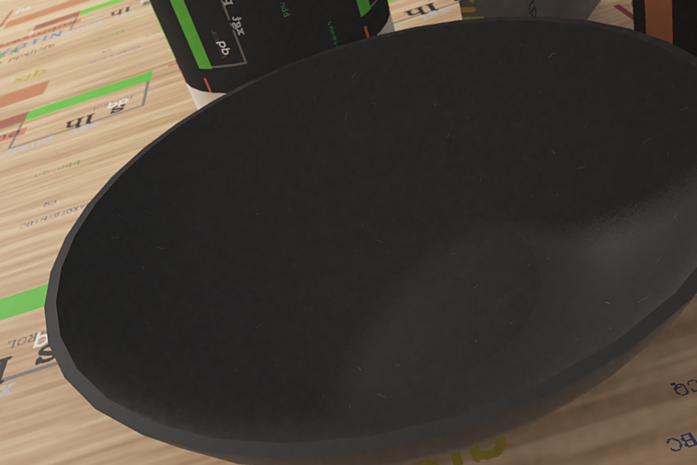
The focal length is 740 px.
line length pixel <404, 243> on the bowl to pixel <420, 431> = 11.7cm.
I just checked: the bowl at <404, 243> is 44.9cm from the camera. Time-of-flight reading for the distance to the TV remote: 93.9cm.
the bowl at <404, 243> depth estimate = 44.9cm.
